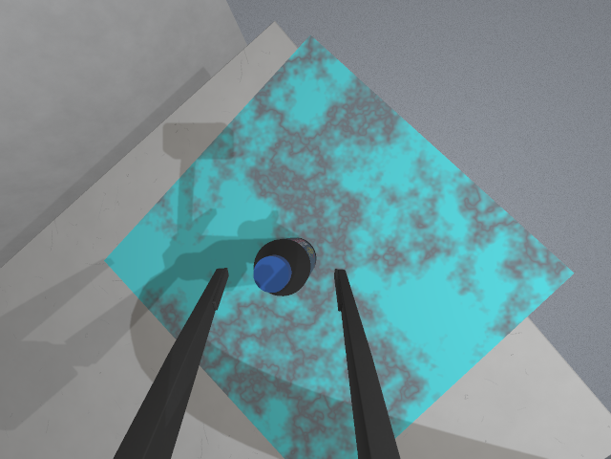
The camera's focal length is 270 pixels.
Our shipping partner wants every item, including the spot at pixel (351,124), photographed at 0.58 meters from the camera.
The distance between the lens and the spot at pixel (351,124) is 0.36 meters.
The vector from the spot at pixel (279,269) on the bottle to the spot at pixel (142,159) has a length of 0.3 meters.
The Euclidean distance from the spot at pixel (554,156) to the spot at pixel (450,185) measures 1.08 meters.
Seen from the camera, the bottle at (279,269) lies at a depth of 0.22 meters.
